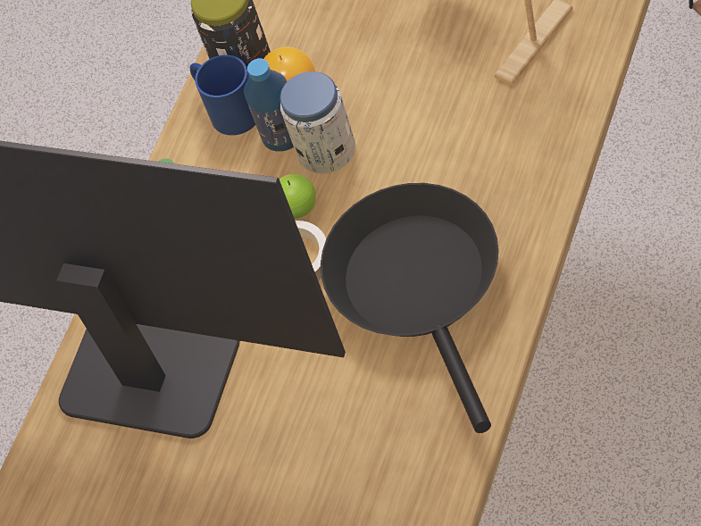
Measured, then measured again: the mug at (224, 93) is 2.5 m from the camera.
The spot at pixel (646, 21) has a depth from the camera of 3.3 m.
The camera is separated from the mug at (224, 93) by 2.5 m.
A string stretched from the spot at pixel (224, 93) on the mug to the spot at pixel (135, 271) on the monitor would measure 0.5 m.
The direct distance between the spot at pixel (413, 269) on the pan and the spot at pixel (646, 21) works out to 1.2 m.
